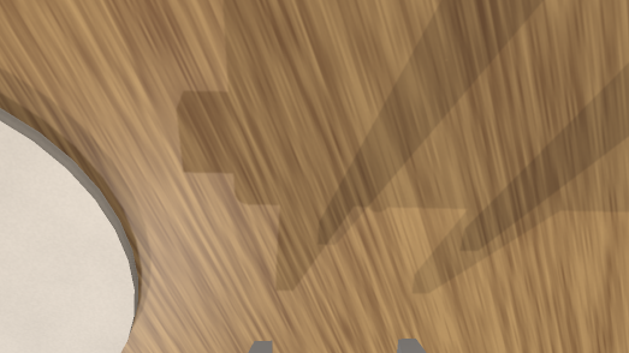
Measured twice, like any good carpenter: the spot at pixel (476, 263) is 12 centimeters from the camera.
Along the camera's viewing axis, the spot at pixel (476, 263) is 12 centimeters out.
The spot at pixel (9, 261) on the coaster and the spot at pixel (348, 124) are 7.2 centimeters apart.
